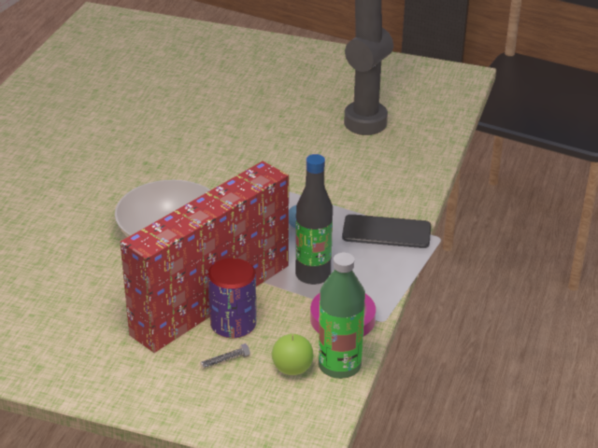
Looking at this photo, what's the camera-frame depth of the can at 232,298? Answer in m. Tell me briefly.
Around 1.88 metres.

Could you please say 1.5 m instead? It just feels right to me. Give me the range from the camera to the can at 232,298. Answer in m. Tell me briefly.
That's 1.88 metres.

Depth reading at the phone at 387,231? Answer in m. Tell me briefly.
I'd estimate 2.14 metres.

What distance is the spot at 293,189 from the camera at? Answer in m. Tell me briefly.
The spot at 293,189 sits about 2.26 metres away.

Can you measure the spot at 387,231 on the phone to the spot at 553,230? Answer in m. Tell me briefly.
Looks like 1.63 metres.

